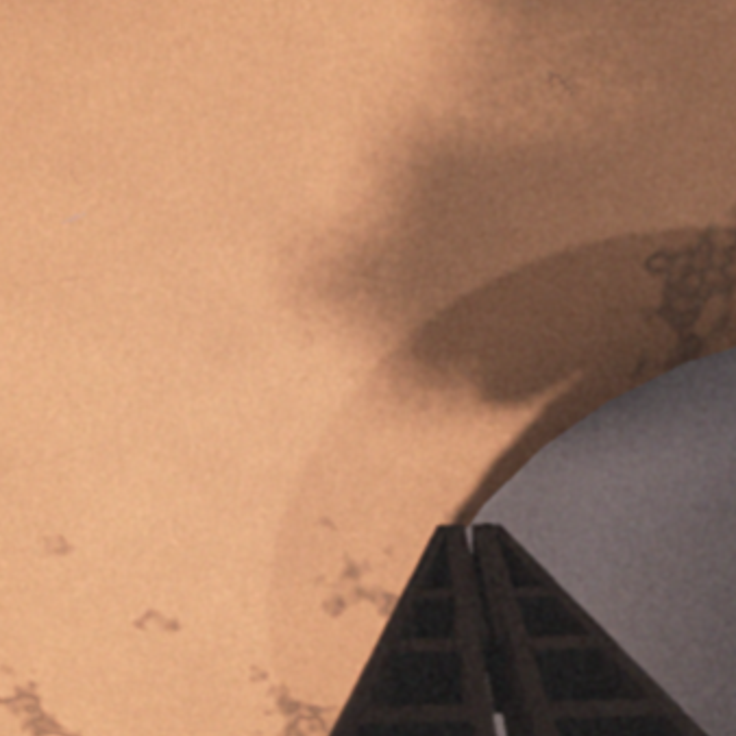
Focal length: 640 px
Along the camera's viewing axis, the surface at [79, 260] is 148 mm out.
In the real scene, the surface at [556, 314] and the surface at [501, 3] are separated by 65 mm, point to point.
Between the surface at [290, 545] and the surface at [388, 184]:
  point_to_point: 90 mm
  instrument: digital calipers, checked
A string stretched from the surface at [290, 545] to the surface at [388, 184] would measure 90 mm.
